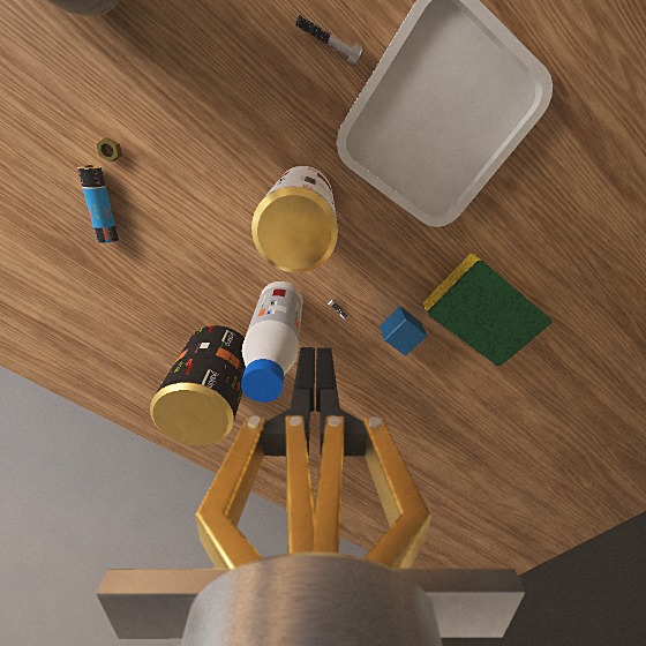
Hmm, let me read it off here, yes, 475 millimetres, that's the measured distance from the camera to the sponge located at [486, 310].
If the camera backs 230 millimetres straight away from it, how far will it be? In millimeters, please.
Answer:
705 millimetres
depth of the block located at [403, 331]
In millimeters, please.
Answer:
482 millimetres
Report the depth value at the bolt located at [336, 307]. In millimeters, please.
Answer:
501 millimetres
